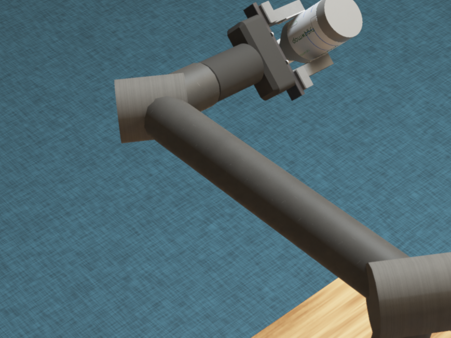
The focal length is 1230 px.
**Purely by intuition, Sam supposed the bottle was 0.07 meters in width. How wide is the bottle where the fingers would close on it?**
~0.05 meters

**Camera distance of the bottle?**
~1.33 meters

